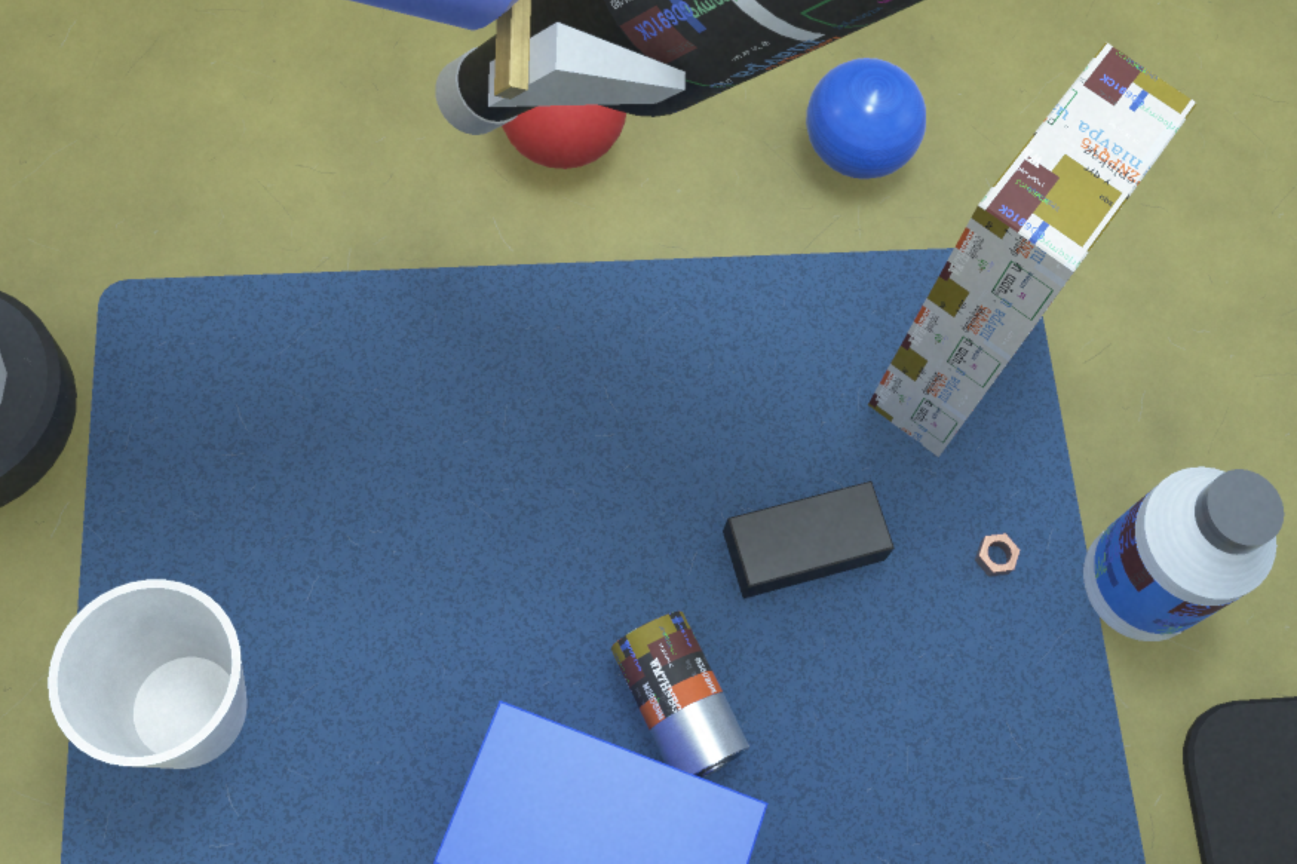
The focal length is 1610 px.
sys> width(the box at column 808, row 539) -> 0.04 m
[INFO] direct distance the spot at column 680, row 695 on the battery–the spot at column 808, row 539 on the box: 0.1 m
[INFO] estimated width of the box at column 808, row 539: 0.04 m
